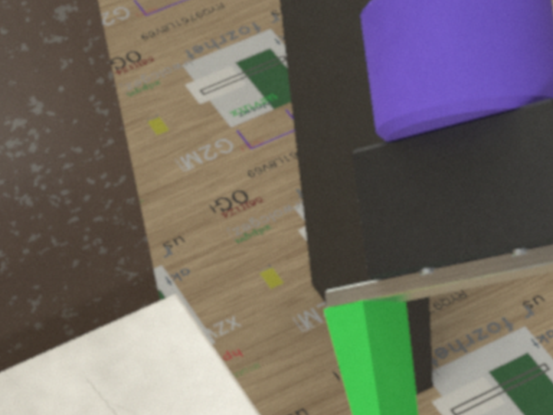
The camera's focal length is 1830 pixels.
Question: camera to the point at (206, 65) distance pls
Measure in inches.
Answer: Approx. 99.1 inches

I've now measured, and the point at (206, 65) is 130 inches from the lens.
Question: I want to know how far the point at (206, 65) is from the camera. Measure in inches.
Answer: 130 inches

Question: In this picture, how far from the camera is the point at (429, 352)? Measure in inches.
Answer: Approx. 105.3 inches

